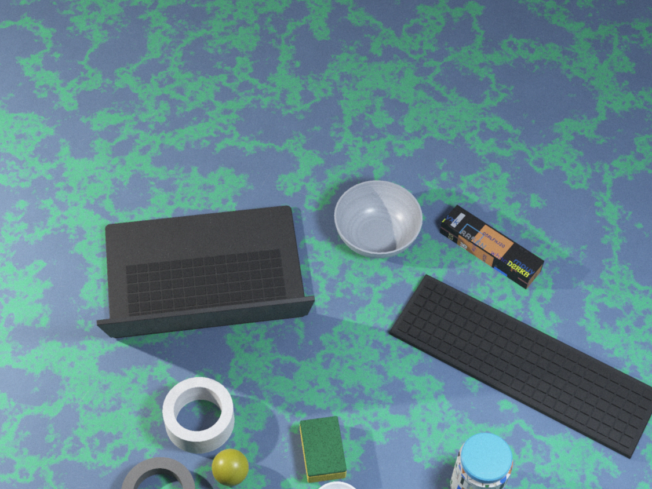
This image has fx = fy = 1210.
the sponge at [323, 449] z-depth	1.88 metres.
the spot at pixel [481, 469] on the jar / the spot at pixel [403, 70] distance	0.87 metres.
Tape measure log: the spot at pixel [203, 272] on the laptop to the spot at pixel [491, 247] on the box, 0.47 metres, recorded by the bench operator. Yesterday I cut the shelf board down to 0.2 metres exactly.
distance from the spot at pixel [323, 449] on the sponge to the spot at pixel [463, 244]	0.44 metres.
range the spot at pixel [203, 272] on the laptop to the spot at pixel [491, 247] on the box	0.47 metres.
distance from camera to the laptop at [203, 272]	1.96 metres.
